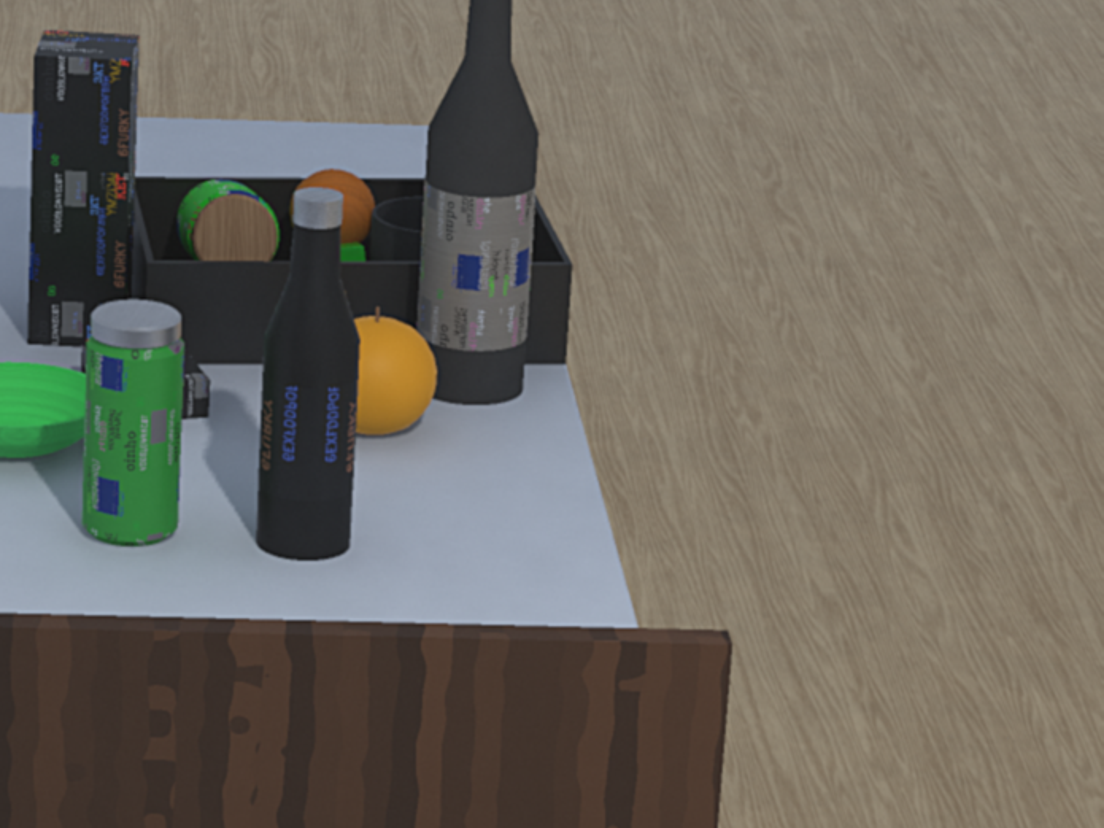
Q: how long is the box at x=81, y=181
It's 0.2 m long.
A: 0.2 m.
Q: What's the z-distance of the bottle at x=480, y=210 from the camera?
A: 2.8 m.
